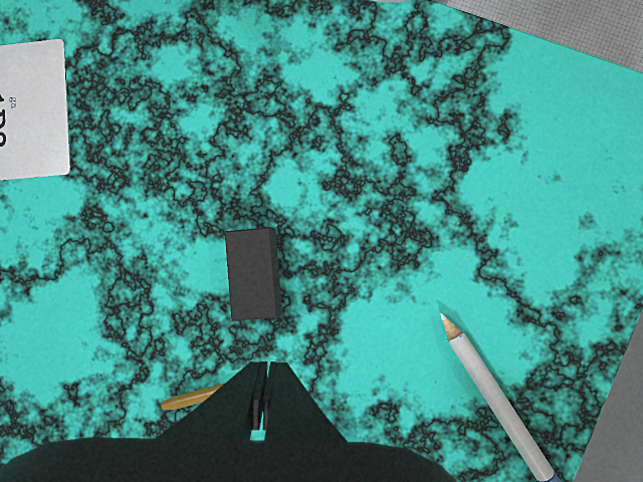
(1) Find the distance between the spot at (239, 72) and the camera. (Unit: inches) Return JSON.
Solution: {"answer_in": 10.3}
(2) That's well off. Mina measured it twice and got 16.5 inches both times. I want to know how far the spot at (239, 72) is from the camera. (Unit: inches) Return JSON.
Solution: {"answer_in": 16.5}
